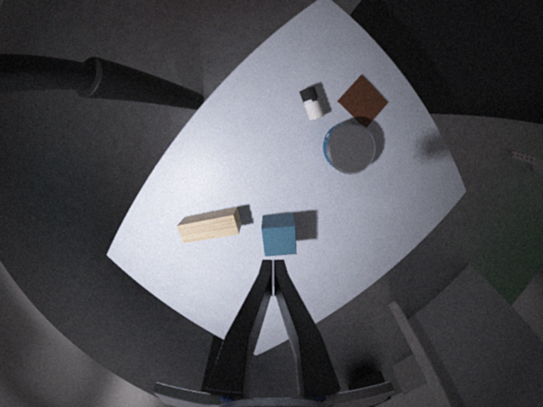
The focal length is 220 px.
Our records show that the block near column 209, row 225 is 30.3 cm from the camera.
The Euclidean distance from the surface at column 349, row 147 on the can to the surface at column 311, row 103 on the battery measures 7.7 cm.
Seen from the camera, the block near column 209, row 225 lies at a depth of 30.3 cm.
